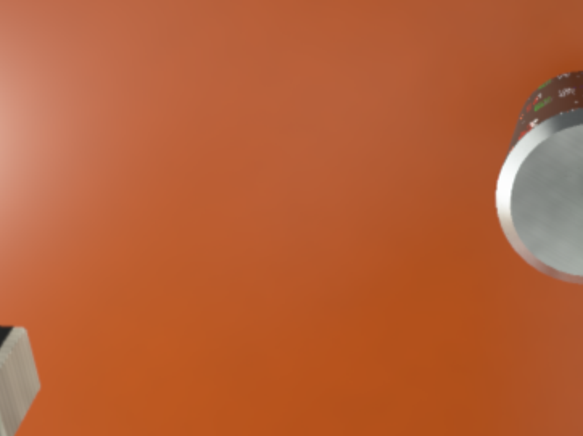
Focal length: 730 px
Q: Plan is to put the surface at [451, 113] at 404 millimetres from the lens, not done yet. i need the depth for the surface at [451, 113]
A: I'd say 343 millimetres.
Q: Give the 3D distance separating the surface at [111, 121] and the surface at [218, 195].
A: Straight line: 72 millimetres.
